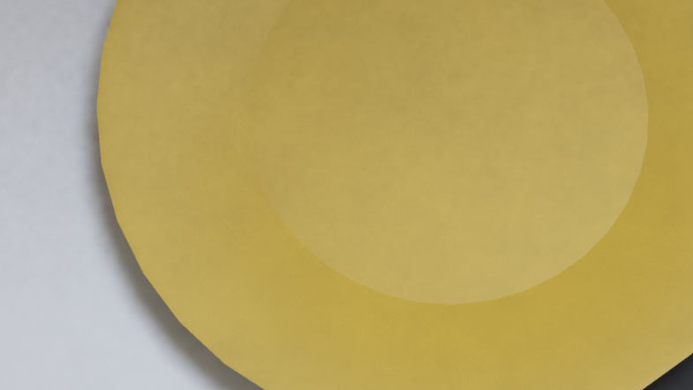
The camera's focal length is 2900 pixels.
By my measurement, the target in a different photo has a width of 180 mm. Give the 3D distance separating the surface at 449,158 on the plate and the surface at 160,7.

Roughly 118 mm.

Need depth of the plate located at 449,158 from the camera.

I'd say 1040 mm.

